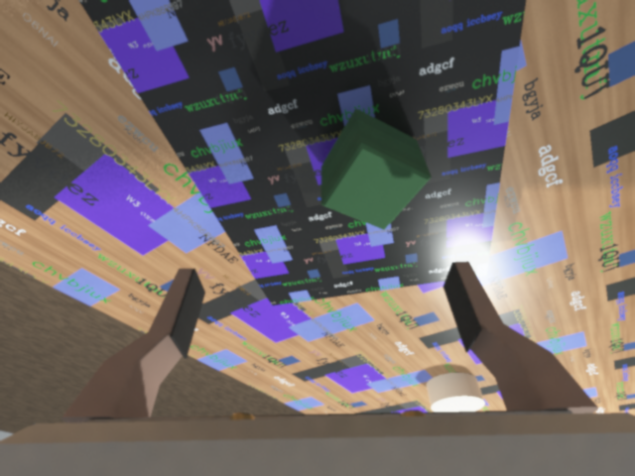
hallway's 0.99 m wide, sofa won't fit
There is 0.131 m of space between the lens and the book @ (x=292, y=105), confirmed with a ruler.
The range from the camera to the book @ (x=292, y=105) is 0.131 m.
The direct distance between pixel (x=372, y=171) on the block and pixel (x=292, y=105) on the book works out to 0.044 m.
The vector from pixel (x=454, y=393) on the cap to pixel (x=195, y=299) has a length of 0.341 m.
